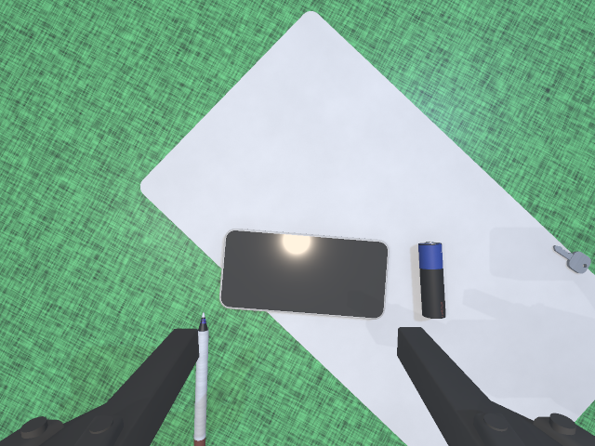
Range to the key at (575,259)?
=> 30.4 centimeters
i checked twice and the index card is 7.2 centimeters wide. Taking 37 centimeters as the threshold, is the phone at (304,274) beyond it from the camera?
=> no
